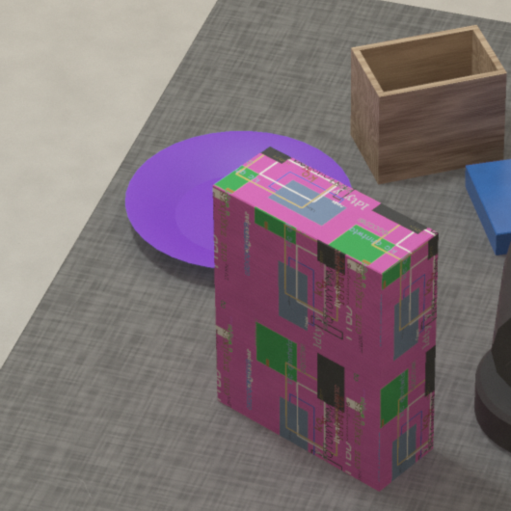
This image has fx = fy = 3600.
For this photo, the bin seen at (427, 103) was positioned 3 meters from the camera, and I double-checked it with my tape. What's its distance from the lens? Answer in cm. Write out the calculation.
Depth ≈ 300.0 cm (from the question)
There's nothing to calculate: the depth is 300.0 cm.
